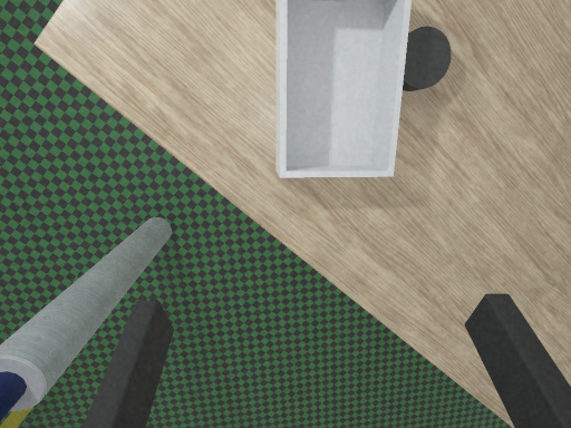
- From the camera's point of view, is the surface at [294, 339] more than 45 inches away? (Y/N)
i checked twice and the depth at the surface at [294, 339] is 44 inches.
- N
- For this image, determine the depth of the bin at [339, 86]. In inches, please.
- 13 inches
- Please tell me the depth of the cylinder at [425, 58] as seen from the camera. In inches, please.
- 12 inches
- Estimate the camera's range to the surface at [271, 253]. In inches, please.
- 40 inches
